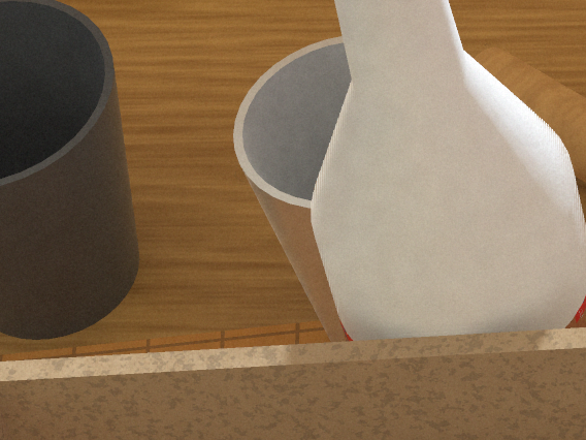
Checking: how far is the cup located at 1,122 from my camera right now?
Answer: 1.395 m
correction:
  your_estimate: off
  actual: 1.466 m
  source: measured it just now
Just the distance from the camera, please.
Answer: 1.466 m
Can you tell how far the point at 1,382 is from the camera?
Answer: 1.209 m
